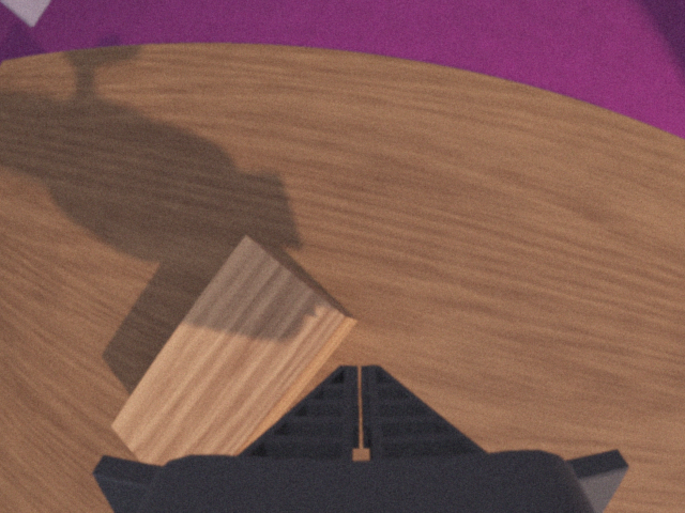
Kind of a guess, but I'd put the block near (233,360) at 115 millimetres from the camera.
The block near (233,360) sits 138 millimetres from the camera.
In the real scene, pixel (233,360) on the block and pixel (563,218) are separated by 143 millimetres, point to point.
